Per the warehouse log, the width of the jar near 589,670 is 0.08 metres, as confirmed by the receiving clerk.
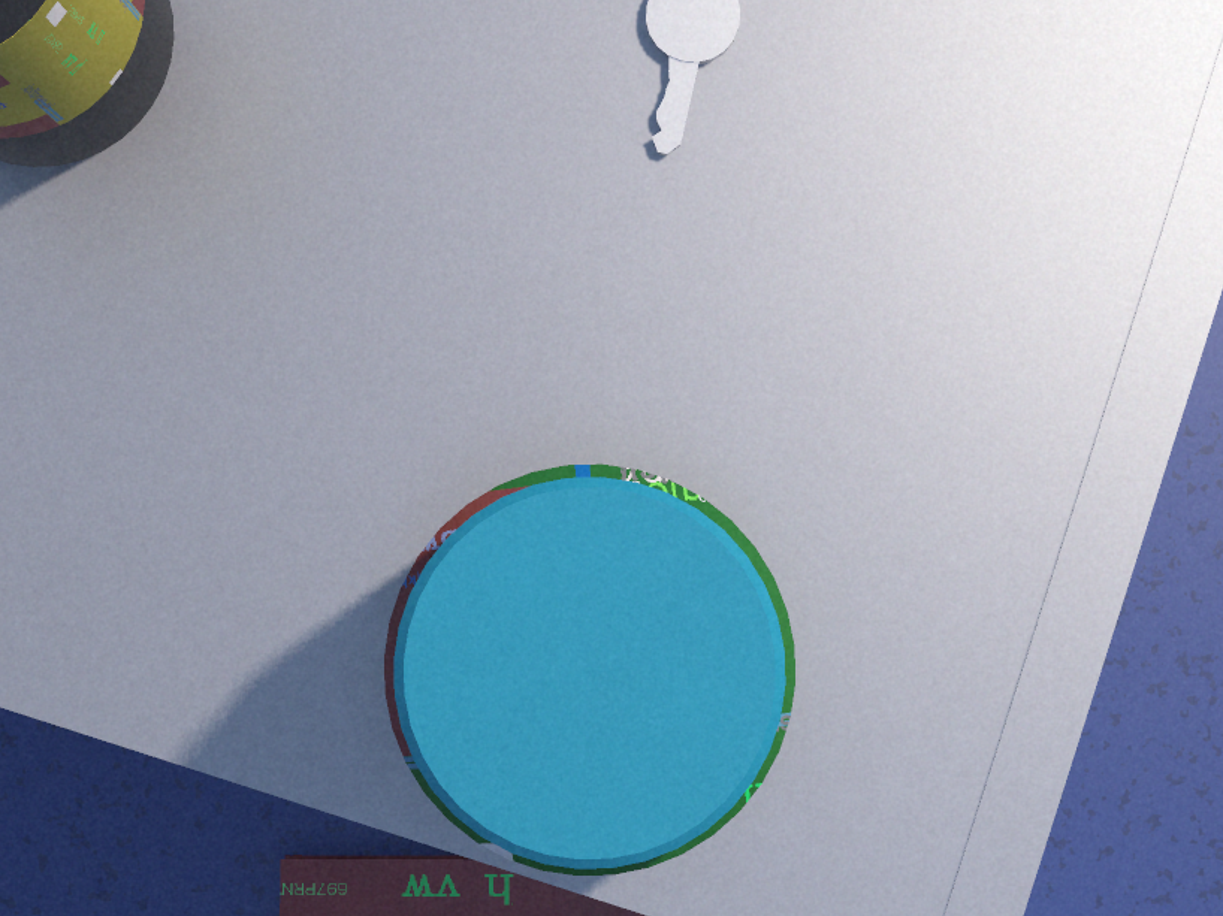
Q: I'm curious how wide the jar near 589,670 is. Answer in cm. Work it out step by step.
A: True size = 8.0 cm (as stated)
Answer: 8.0 cm
